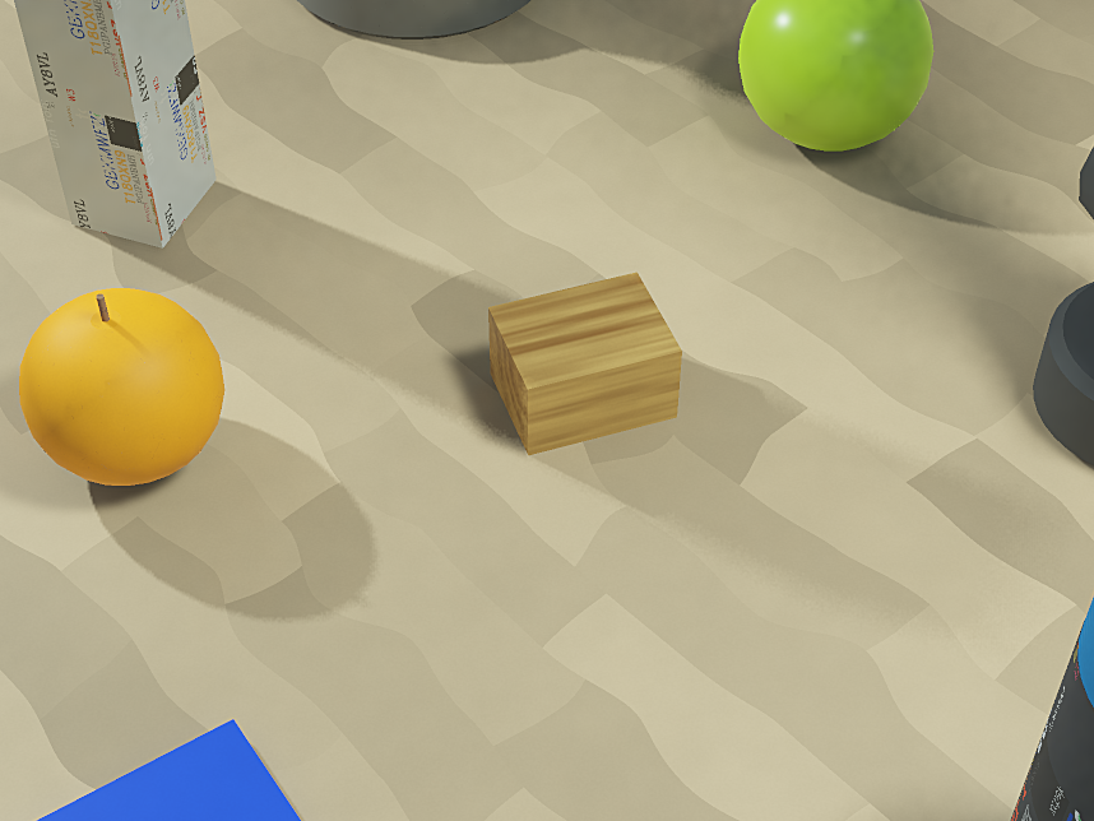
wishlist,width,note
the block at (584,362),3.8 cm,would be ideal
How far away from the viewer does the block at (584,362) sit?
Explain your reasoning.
Physical size ≈ 6.6 cm
Opposite edges: (495, 384), (675, 339)
Apparent size = √((675 − 495)² + (384 − 339)²) = 186 px
Focal length ≈ 1810 px
Depth = focal length × physical size ÷ apparent size = 1810 × 6.6 ÷ 186 = 64.2 cm
